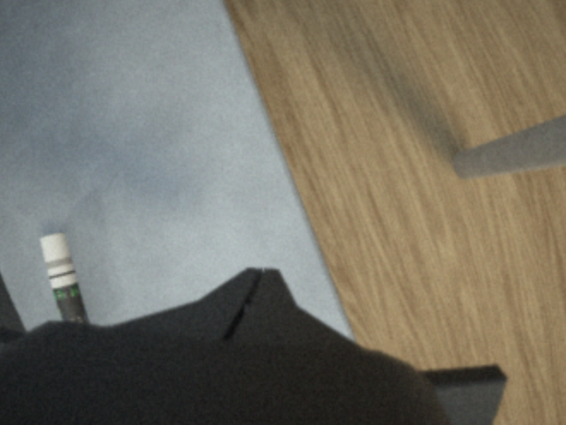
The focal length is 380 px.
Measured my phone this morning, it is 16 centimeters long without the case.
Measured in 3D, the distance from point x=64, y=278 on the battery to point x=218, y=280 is 10 centimeters.
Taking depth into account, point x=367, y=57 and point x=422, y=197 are 46.2 centimeters apart.
